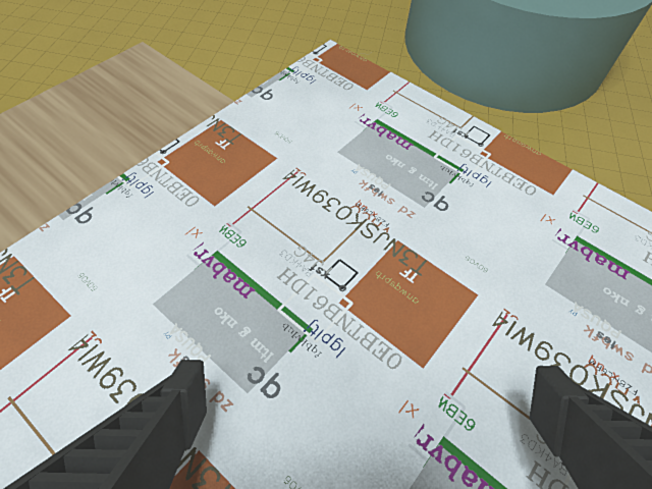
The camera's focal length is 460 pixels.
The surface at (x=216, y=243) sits 17 cm from the camera.
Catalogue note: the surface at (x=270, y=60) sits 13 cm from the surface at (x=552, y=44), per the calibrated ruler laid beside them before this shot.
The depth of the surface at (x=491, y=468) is 13 cm.
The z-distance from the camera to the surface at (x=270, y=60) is 24 cm.
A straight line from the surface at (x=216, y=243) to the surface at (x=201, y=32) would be 14 cm long.
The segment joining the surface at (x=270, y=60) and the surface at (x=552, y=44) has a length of 13 cm.
